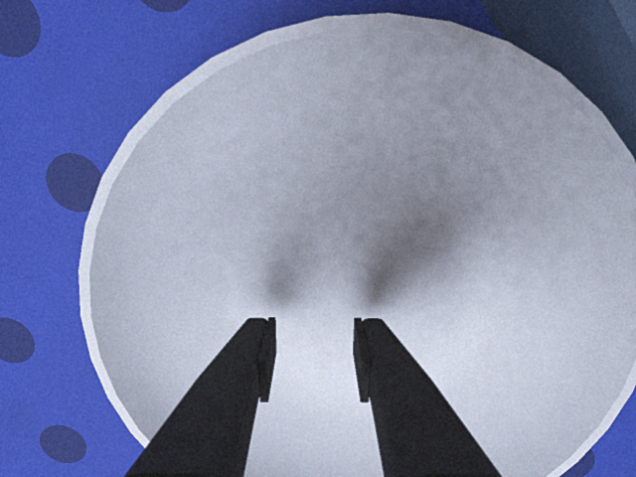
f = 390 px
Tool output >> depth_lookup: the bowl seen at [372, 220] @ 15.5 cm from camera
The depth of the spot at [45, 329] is 18 cm.
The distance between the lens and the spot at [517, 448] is 15.4 cm.
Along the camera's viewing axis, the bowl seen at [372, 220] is 15.5 cm out.
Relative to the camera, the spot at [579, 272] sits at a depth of 13.9 cm.
